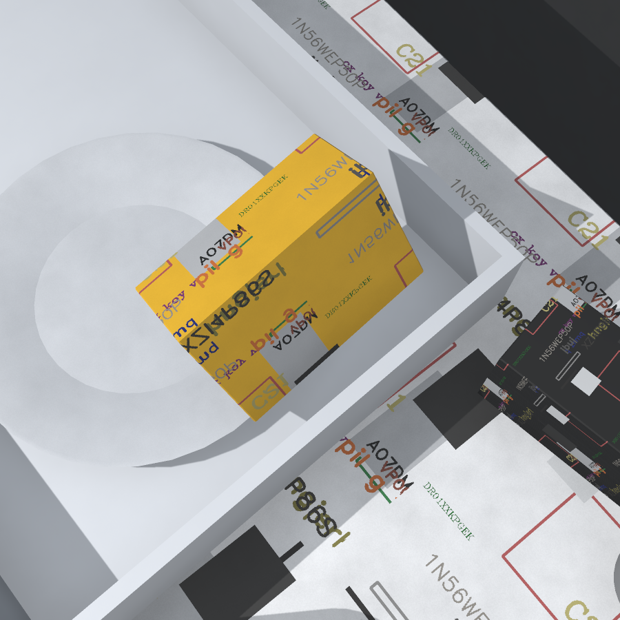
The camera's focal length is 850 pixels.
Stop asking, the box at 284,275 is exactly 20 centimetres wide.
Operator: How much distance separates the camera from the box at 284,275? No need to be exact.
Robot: The camera is 67 centimetres from the box at 284,275.
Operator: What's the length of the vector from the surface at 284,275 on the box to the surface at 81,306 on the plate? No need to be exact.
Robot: I get 26 centimetres.
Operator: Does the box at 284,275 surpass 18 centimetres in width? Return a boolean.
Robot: true
